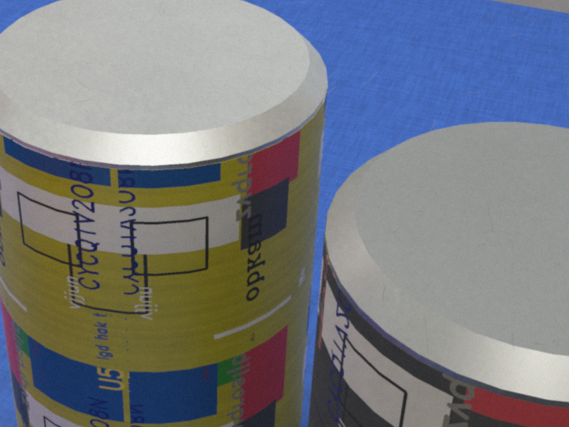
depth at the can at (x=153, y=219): 7.9 in
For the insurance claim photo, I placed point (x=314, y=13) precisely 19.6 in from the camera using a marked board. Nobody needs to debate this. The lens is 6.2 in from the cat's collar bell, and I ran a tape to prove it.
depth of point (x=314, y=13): 19.6 in
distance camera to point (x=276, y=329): 9.3 in
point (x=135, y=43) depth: 8.8 in
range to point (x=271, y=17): 9.4 in
